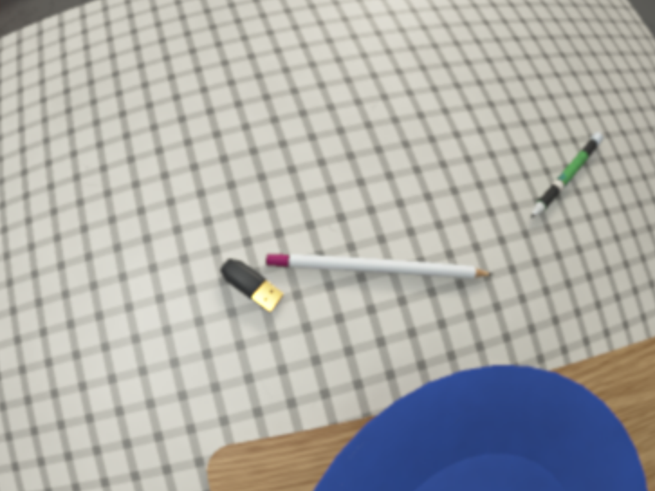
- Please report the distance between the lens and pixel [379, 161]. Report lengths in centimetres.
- About 29.4 centimetres
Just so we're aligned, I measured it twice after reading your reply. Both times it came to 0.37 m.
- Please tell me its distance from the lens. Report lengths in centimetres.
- 37 centimetres
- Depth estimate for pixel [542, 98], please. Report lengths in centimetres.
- About 41.1 centimetres
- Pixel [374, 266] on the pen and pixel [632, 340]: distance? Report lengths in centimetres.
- About 23 centimetres
